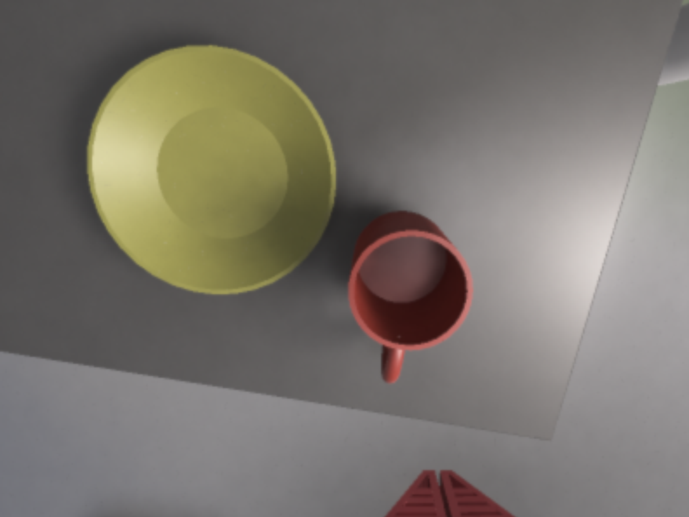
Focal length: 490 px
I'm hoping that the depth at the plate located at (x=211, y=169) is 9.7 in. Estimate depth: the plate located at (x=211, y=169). Roughly 13.5 in.
